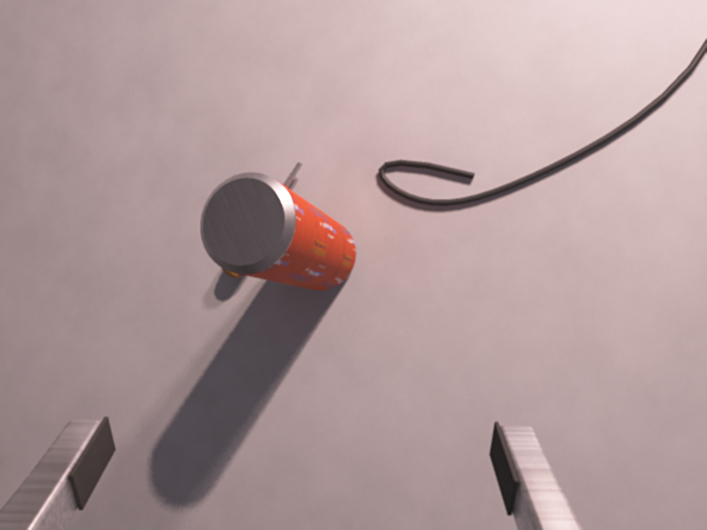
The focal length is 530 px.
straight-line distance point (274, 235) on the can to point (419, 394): 17.1 cm
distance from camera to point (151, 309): 42.9 cm
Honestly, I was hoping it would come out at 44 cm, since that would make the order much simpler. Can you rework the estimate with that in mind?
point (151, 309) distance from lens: 42.9 cm
